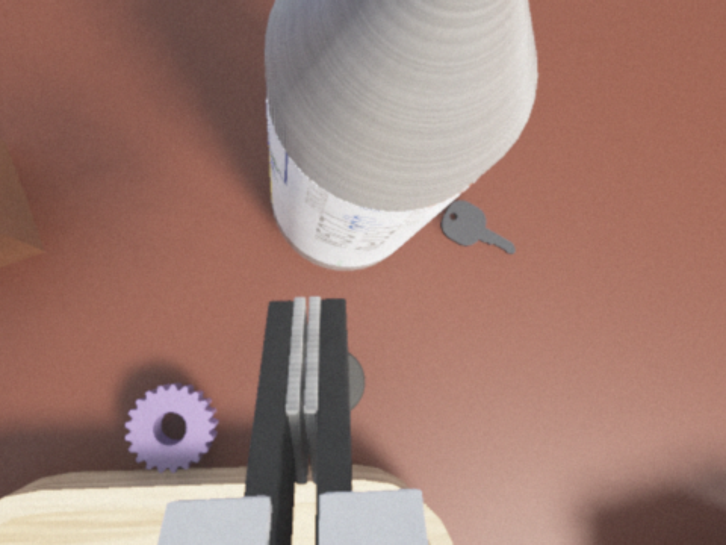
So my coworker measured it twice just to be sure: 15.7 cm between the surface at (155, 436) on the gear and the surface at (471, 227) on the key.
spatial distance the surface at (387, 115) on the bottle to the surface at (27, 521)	21.5 cm.
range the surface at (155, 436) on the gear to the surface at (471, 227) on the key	15.7 cm.
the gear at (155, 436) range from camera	23 cm.
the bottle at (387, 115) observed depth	11.6 cm.
